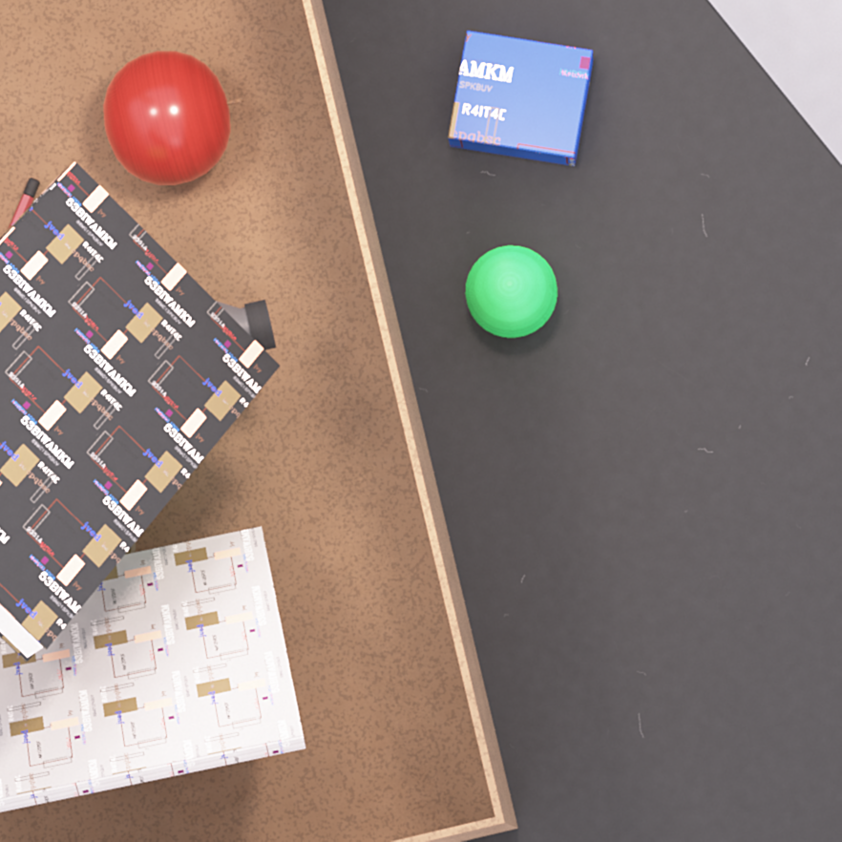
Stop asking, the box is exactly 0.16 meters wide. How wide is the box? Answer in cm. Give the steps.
Real size = 16.0 cm (from the question)
No estimate is needed, so the answer is 16.0 cm.
